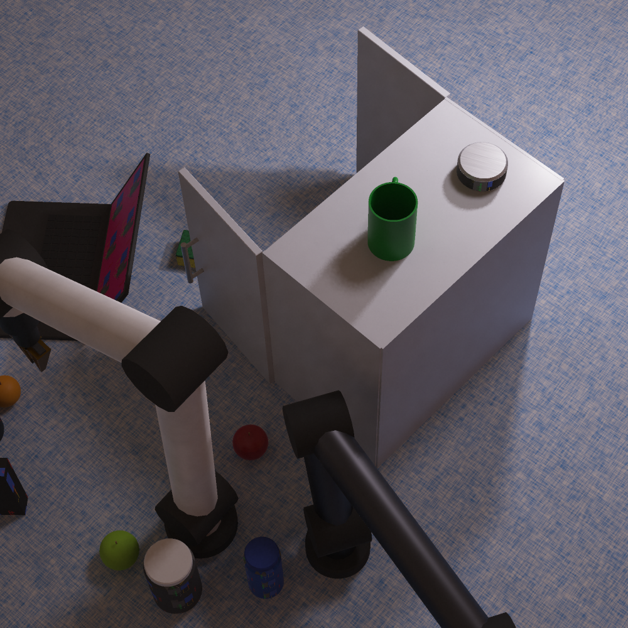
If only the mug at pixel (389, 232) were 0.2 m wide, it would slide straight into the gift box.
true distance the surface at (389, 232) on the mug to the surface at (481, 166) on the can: 0.24 m.
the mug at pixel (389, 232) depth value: 2.04 m.
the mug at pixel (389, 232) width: 0.08 m.
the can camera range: 2.16 m.
